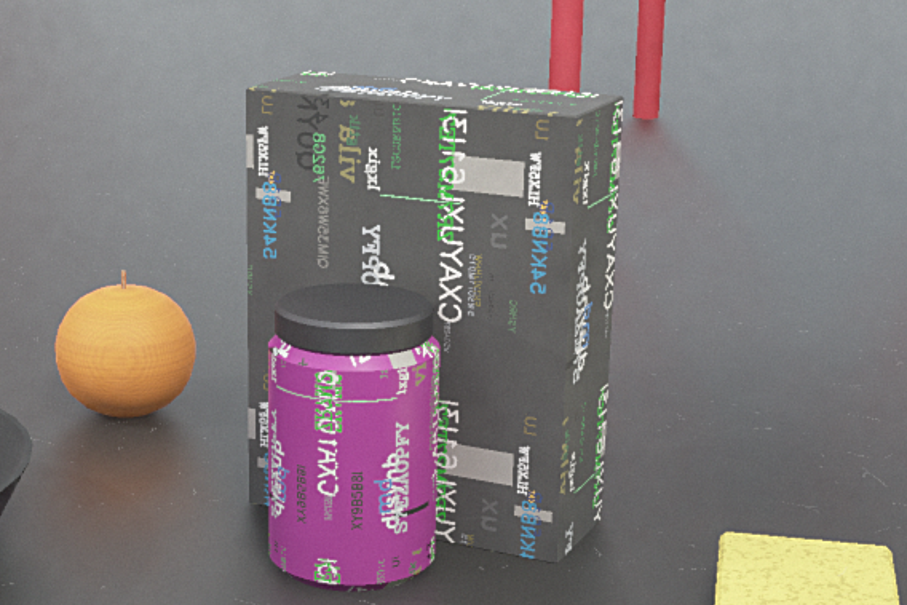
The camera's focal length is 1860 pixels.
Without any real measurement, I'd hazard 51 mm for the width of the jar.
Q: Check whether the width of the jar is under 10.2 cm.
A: yes
